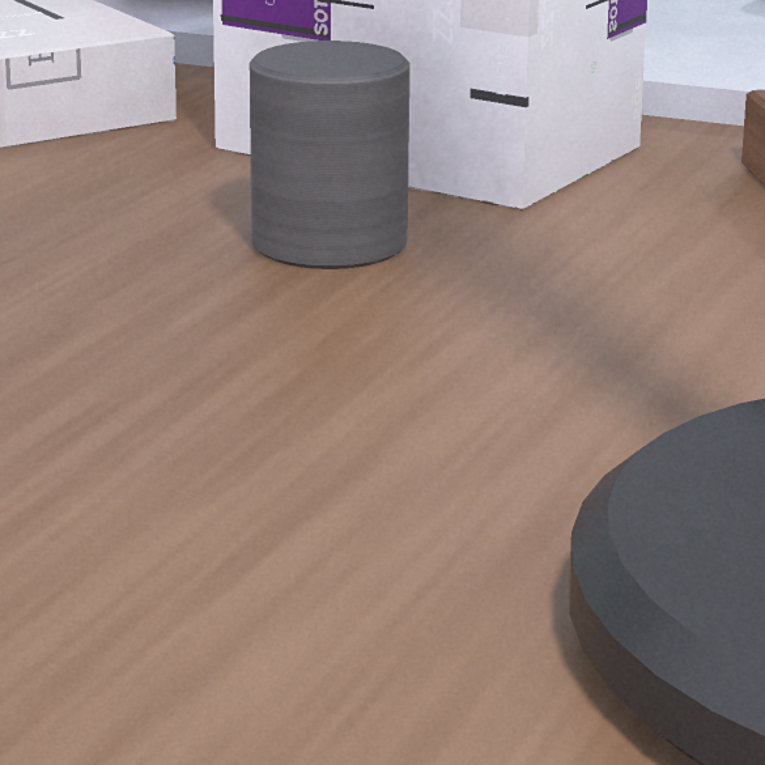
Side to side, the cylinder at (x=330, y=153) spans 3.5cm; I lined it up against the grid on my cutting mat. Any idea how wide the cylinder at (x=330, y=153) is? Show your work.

Real size = 3.5 cm (from the question)
No estimate is needed, so the answer is 3.5 cm.
